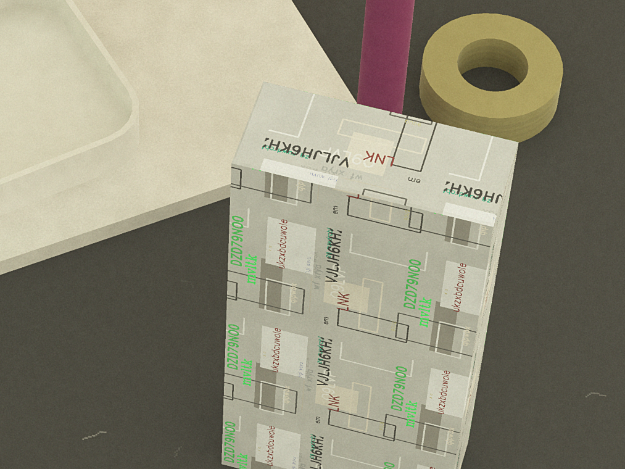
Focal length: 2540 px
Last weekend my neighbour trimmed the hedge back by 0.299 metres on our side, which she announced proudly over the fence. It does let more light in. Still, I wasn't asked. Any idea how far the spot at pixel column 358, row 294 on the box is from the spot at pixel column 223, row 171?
About 0.208 metres.
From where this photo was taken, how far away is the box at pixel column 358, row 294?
About 0.91 metres.
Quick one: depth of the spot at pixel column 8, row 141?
About 1.105 metres.
